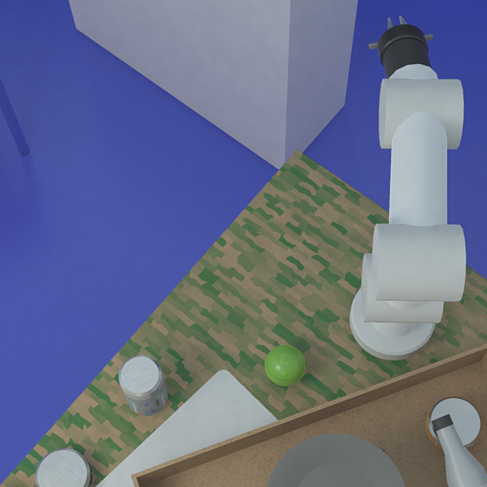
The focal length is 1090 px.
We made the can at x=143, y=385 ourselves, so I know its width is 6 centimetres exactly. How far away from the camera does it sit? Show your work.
Real size = 6.0 cm (your figure)
Edges: (123, 392), (163, 379)
Size in the image = sqrt((163 - 123)^2 + (392 - 379)^2) = 42 px
Distance = focal length * real size / size in the image = 1090 * 6.0 / 42 = 155.7 cm
